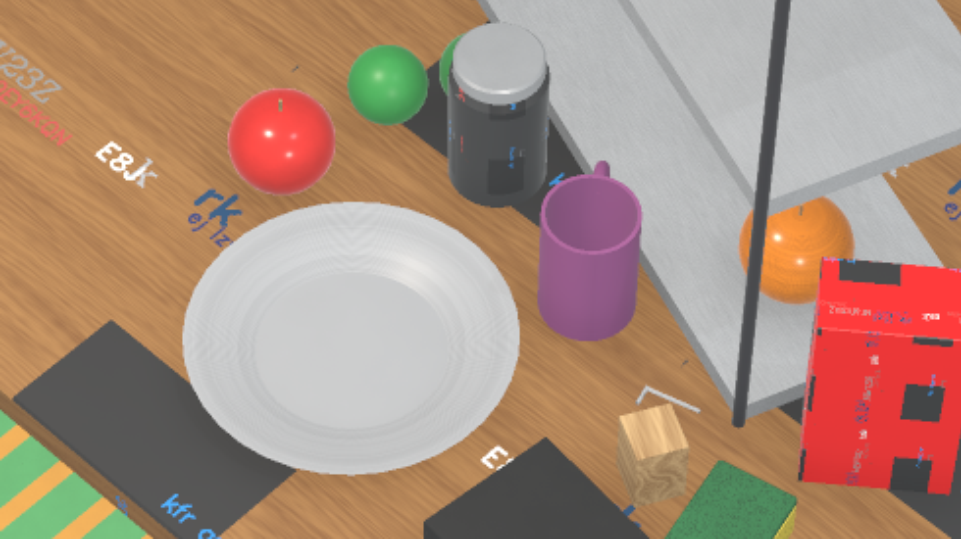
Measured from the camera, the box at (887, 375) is 2.54 m away.
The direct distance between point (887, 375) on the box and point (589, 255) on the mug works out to 0.22 m.
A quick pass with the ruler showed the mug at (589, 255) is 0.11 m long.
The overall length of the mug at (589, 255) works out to 0.11 m.
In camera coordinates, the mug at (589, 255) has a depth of 2.55 m.
